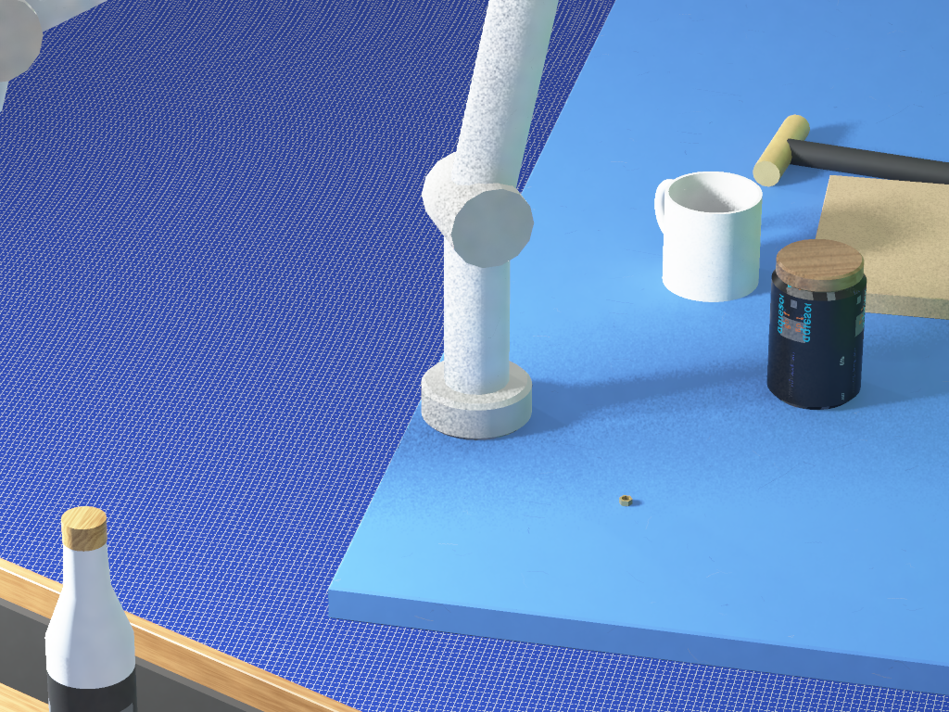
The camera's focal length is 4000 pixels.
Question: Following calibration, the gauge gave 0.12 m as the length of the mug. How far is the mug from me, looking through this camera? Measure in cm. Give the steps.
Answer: True span = 12.0 cm (as stated)
Edges: (708, 171), (708, 301)
Span in pixels = 301 - 171 = 130 px
Distance = focal length * true span / span in pixels = 4000 * 12.0 / 130 = 369.2 cm
